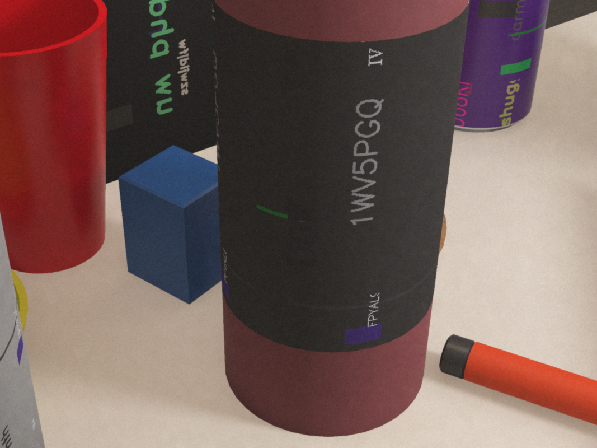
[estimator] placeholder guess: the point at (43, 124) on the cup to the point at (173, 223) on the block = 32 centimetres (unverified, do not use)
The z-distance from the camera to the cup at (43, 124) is 37.1 centimetres.
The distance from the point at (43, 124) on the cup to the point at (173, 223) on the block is 6.2 centimetres.
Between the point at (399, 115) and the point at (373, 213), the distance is 3.2 centimetres.
